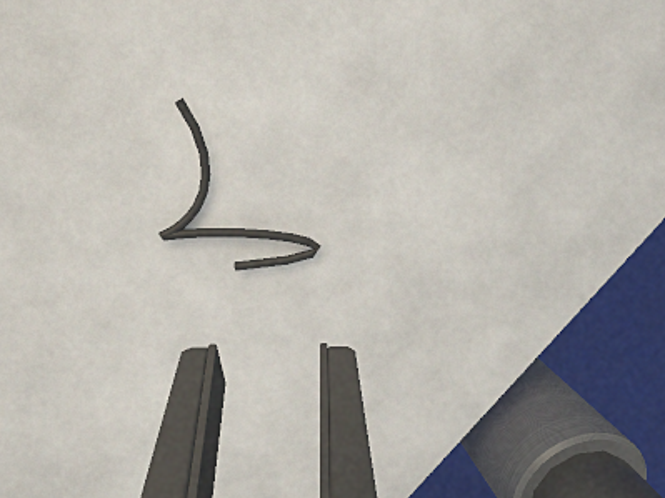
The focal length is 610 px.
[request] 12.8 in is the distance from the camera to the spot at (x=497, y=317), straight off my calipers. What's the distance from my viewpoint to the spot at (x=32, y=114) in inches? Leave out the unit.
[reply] 10
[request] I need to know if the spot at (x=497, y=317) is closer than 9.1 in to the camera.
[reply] Nope
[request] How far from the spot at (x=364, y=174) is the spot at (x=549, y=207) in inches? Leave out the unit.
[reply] 3.8
